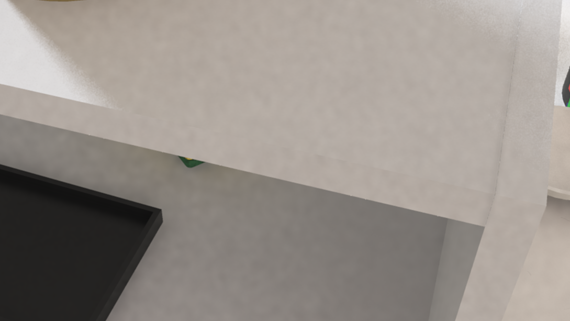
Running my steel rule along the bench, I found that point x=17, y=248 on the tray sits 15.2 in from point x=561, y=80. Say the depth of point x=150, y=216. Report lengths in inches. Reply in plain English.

The camera is separated from point x=150, y=216 by 17.8 in.

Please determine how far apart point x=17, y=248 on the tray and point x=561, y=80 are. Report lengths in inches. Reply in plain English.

Between point x=17, y=248 on the tray and point x=561, y=80, the distance is 15.2 in.

